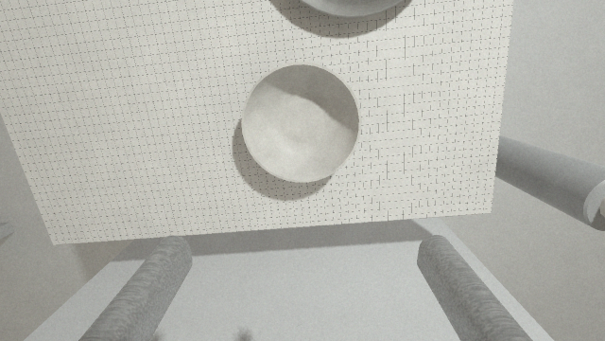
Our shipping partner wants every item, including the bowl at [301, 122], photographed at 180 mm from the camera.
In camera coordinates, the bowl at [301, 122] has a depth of 409 mm.
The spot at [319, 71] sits 357 mm from the camera.
